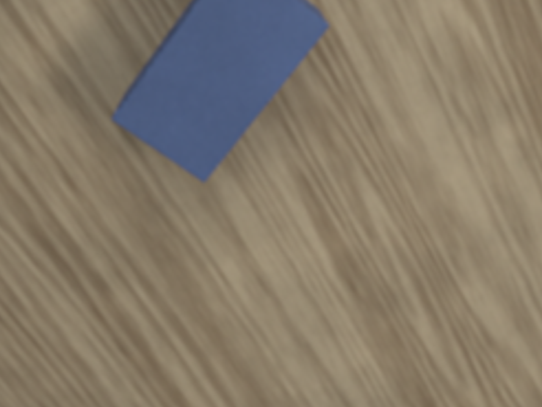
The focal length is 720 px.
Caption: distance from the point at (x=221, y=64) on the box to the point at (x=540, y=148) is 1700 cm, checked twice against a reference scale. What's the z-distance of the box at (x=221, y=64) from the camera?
35.5 cm
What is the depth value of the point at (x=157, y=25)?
39.6 cm
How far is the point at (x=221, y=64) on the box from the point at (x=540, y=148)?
Roughly 20.8 cm. The 1700 cm figure must have the wrong number or unit.
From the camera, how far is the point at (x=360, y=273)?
46.7 cm
